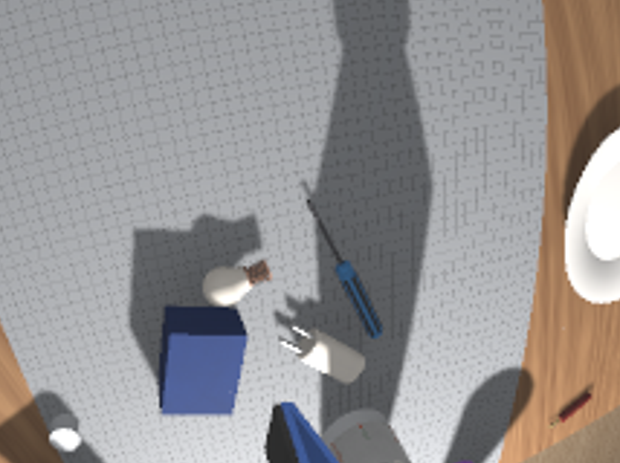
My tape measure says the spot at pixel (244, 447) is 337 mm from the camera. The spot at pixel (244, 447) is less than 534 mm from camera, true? Yes.
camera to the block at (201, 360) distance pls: 268 mm.
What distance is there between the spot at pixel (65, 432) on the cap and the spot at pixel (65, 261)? 103 mm.
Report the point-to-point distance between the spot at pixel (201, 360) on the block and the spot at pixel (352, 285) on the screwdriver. 90 mm.
